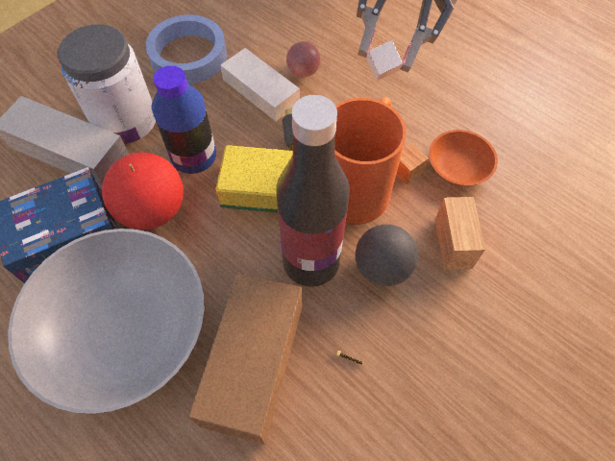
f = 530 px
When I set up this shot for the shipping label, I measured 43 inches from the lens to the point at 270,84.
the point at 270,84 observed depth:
43 inches
